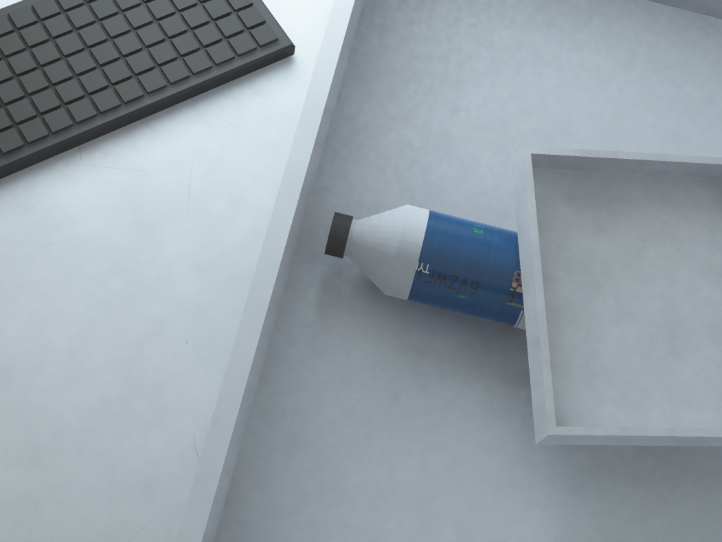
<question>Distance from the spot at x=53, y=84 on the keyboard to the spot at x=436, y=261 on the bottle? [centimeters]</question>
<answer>31.4 cm</answer>
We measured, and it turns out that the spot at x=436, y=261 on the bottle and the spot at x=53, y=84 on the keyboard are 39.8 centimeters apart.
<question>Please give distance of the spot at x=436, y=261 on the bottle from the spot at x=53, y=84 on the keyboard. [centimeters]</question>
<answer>39.8 cm</answer>
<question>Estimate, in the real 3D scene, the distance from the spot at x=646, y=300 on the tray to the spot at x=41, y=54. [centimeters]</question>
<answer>59.6 cm</answer>
